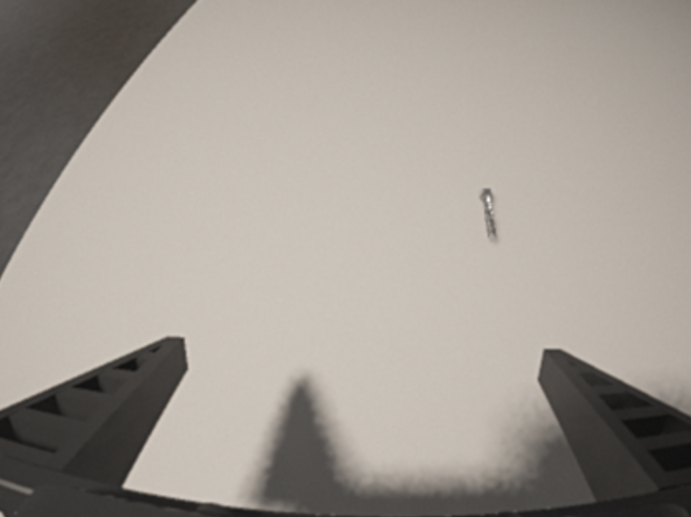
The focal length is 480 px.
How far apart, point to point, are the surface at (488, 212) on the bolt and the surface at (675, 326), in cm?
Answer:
Approx. 9.7 cm
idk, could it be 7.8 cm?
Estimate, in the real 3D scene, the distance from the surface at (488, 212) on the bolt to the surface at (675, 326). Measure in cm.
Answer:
Approx. 9.7 cm
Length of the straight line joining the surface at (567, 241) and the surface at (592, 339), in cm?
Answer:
Approx. 4.9 cm
